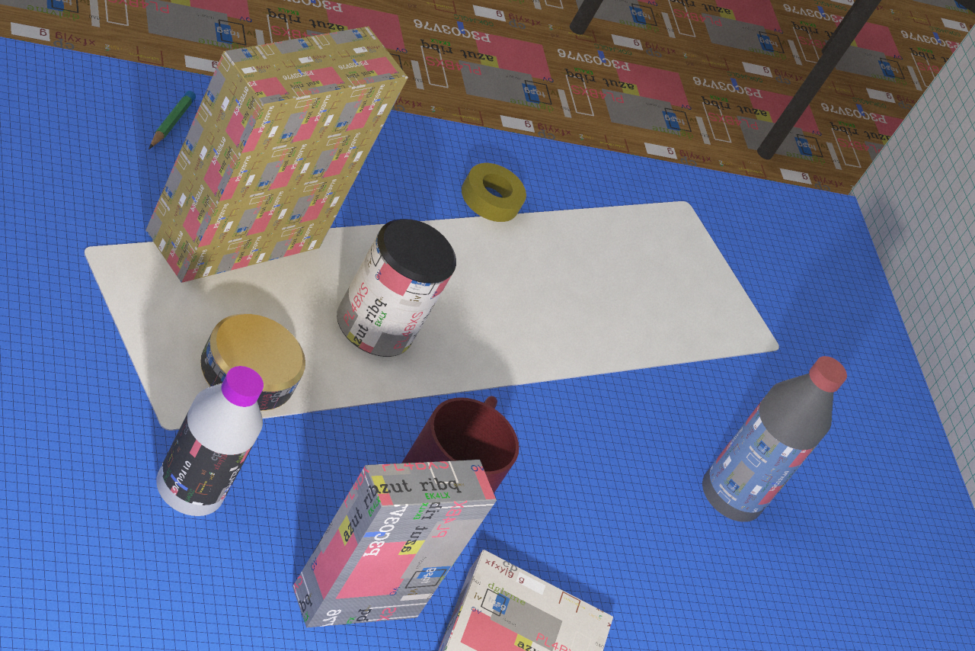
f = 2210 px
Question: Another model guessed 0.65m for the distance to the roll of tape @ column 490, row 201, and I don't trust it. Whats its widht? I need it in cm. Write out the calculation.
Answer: Depth ~ 215.5 cm
Opposite edges: (467, 176), (519, 208)
Size in pixels = sqrt((519 - 467)**2 + (208 - 176)**2) = 61 px
True size = depth * size in pixels / focal length = 215.5 * 61 / 2210 = 5.9 cm
